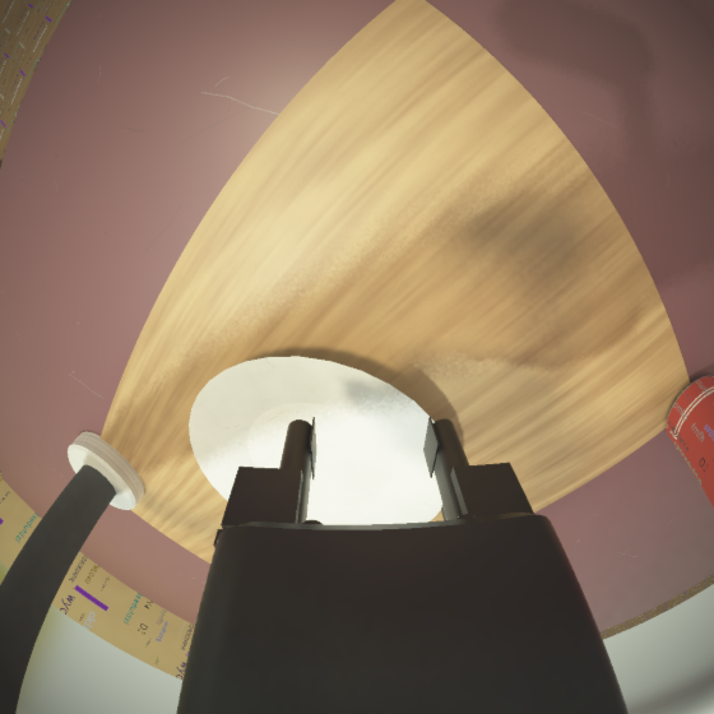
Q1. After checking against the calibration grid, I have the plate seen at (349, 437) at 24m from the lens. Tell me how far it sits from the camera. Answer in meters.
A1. Roughly 0.199m. The 24m figure must have the wrong number or unit.

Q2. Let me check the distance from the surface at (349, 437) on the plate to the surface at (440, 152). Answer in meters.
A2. 0.156m

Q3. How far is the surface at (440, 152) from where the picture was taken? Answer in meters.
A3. 0.124m

